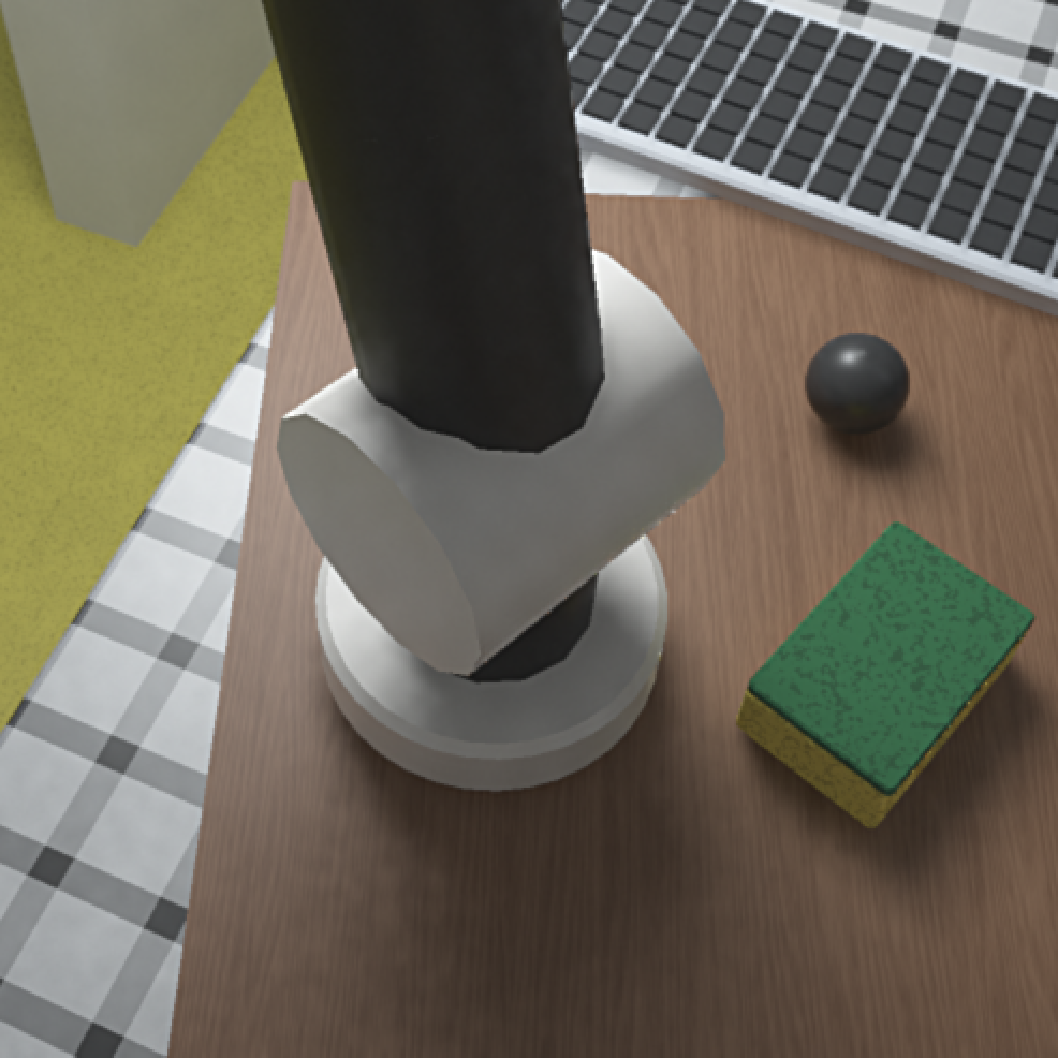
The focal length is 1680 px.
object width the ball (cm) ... 4
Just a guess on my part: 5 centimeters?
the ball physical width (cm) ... 4
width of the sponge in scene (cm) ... 6
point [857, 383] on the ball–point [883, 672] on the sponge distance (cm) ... 13
